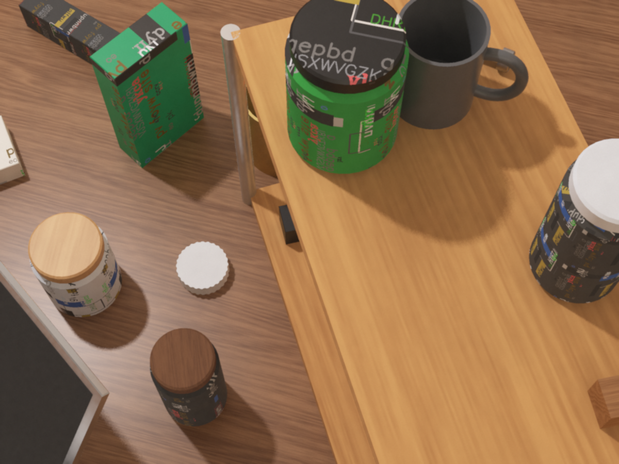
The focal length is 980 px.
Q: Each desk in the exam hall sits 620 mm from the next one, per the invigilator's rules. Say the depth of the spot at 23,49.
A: Roughly 1191 mm.
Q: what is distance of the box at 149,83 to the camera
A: Roughly 1013 mm.
